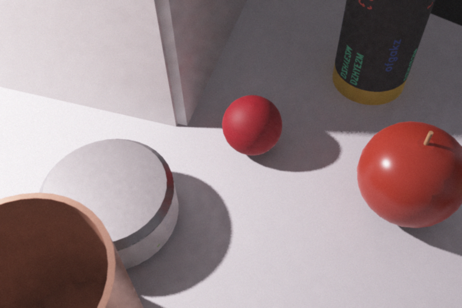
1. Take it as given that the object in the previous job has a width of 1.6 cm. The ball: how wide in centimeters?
4.1 centimeters
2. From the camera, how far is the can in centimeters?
30.3 centimeters
